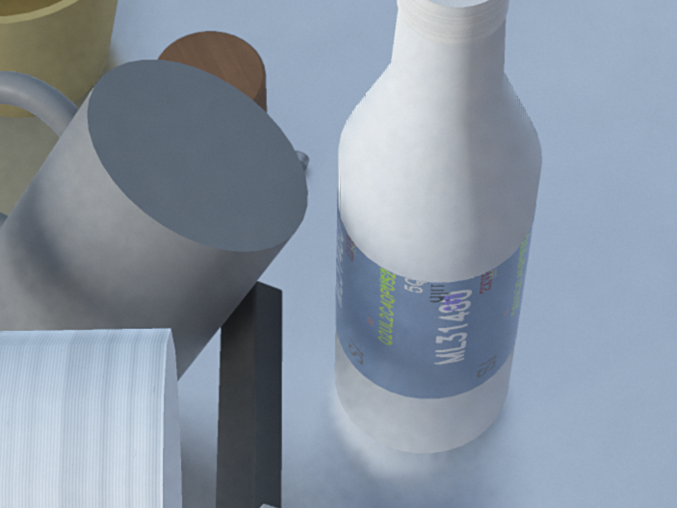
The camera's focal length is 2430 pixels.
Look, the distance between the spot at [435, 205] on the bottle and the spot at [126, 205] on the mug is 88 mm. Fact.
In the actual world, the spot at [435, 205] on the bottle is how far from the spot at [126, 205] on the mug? 88 mm
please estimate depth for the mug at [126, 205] 690 mm
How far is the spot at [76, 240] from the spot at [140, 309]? 28 mm
